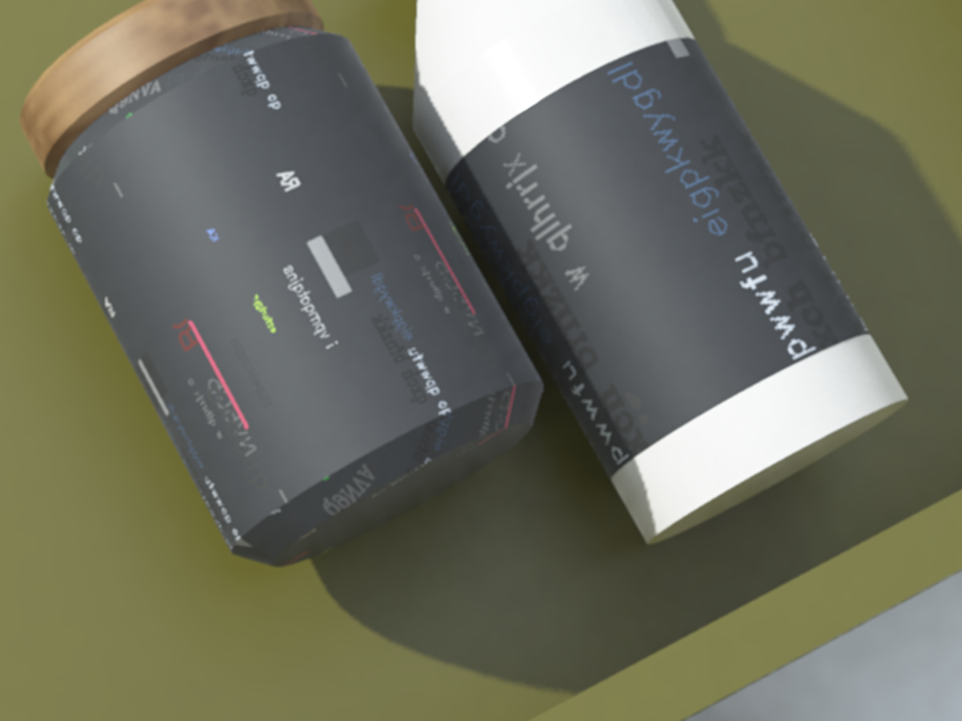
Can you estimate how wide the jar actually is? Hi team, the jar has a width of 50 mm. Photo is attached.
50 mm
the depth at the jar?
about 399 mm
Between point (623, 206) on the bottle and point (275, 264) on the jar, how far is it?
about 53 mm
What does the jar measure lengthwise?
about 84 mm
